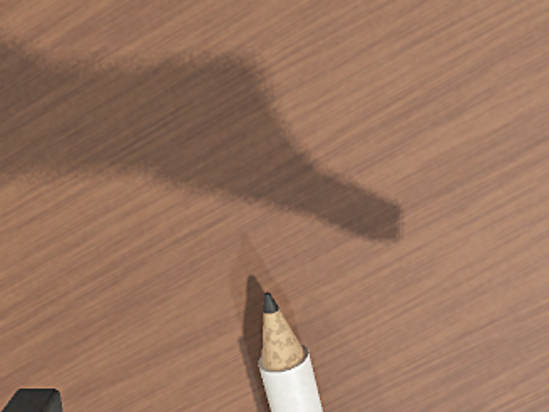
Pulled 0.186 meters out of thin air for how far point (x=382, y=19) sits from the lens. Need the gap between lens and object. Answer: 0.173 meters
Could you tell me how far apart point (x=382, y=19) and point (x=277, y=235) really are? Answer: 0.061 meters
